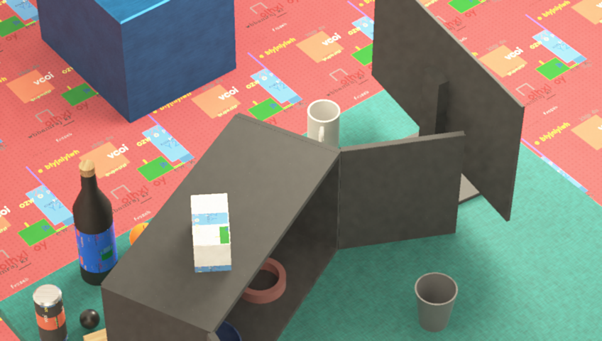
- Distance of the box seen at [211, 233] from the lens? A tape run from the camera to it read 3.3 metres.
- 3.3 metres
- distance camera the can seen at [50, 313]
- 3.51 metres
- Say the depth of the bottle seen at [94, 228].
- 3.59 metres
